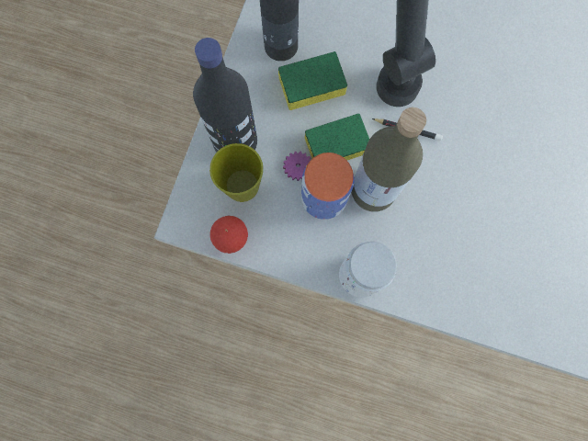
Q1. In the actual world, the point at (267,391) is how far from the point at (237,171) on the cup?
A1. Around 103.2 centimetres.

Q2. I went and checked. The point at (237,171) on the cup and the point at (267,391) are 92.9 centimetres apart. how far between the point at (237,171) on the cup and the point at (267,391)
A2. 92.9 centimetres.

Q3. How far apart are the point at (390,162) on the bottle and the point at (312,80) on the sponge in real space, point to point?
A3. Around 25.6 centimetres.

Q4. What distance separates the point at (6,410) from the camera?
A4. Around 153.8 centimetres.

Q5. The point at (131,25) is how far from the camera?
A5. Around 178.7 centimetres.

